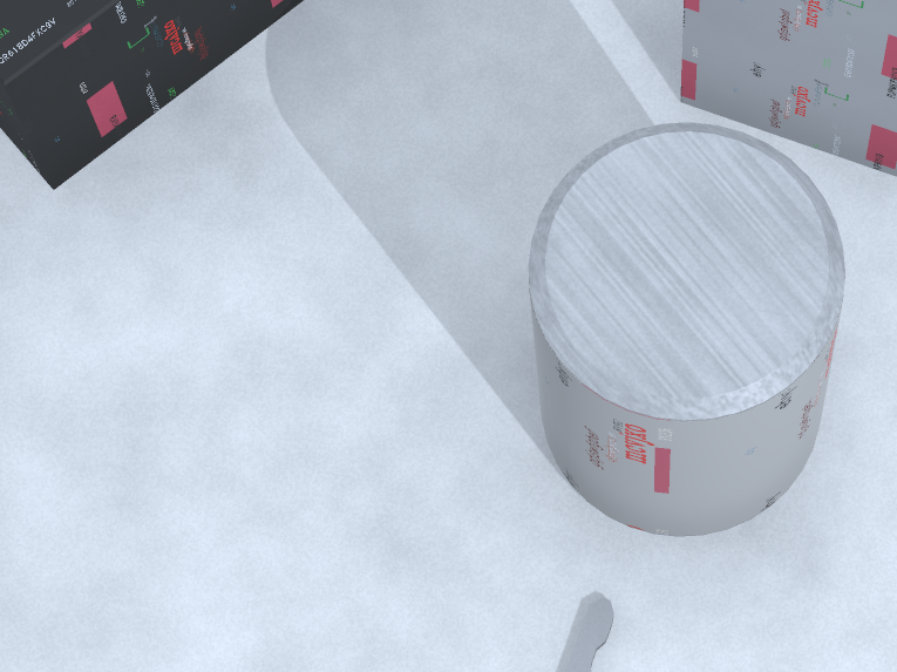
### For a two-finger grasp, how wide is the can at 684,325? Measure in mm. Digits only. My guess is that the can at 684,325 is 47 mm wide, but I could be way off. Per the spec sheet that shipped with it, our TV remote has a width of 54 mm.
71

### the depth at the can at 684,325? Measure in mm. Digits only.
720

